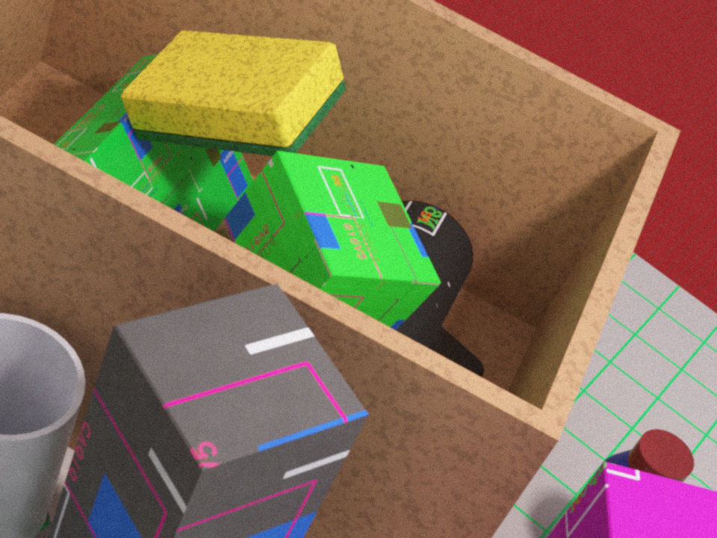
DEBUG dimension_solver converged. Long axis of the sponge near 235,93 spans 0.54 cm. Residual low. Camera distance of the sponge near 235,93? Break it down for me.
0.54 cm can't be right, so I'll go by the picture.
Physical span ≈ 10.9 cm
Edges: (129, 85), (335, 102)
Apparent span = √((335 − 129)² + (102 − 85)²) = 207 px
Focal length ≈ 1440 px
Distance = focal length × physical span / apparent span = 1440 × 10.9 / 207 = 75.8 cm
